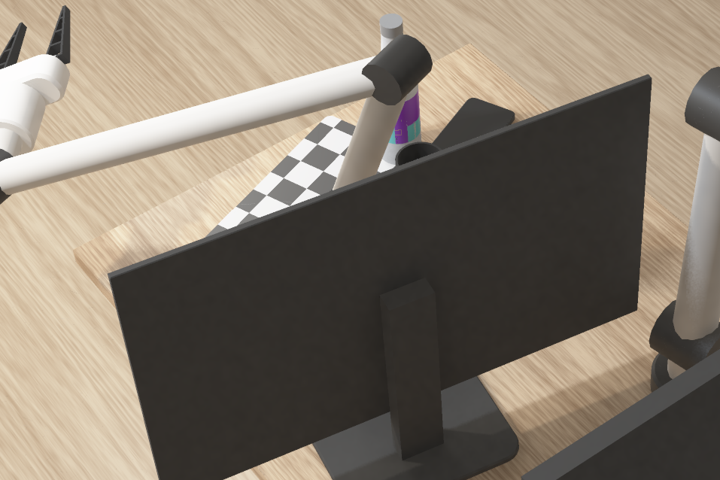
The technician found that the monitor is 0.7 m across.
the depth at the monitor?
2.29 m

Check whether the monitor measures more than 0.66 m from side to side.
yes

